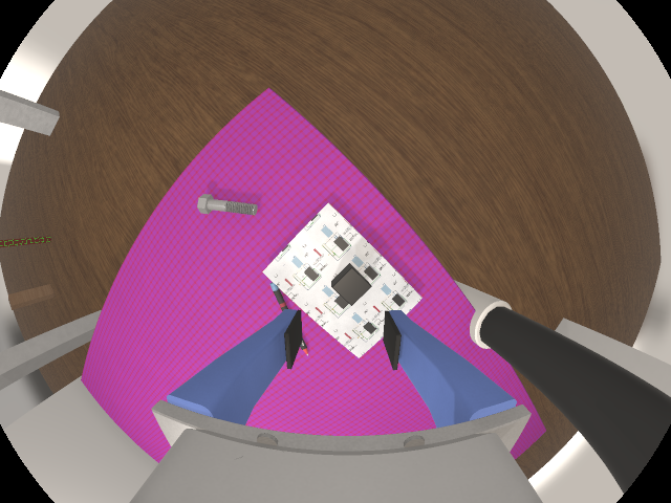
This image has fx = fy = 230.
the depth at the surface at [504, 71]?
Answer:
0.926m
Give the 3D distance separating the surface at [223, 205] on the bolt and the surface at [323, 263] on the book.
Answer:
0.161m
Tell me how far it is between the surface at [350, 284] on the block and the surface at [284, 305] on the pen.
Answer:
0.108m
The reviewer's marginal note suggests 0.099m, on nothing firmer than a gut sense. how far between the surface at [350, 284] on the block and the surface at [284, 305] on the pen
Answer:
0.108m
